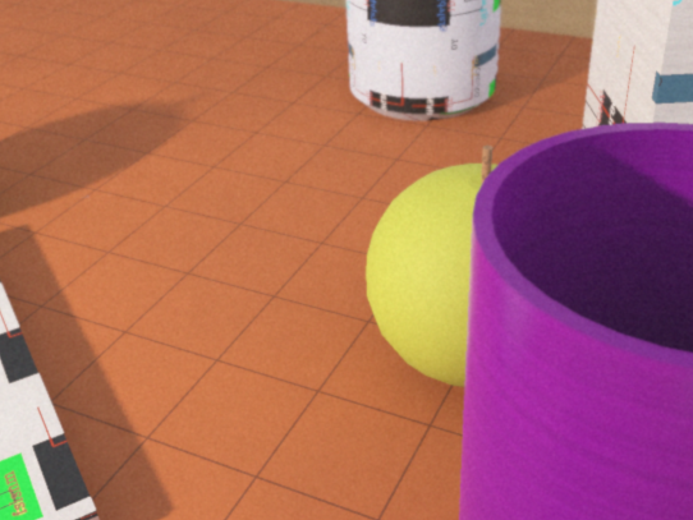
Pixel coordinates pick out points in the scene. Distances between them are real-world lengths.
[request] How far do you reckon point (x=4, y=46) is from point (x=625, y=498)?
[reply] ~0.466 m.
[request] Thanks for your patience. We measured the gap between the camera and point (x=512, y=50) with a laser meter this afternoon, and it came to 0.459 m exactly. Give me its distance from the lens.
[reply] 0.459 m.
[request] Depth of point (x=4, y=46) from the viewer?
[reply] ~0.494 m.
